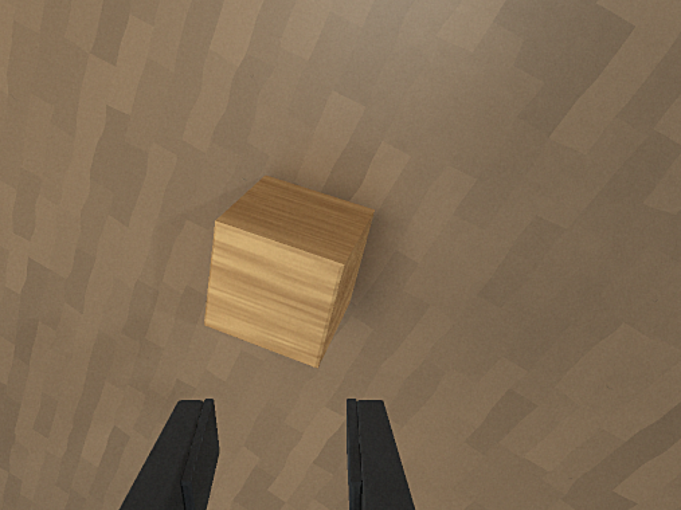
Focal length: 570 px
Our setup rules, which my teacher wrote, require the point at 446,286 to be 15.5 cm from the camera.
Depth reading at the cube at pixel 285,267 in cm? approximately 17.7 cm
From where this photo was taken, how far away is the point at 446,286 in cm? approximately 21.4 cm
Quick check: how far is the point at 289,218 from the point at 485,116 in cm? approximately 7 cm
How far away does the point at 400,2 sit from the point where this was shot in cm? approximately 17.2 cm
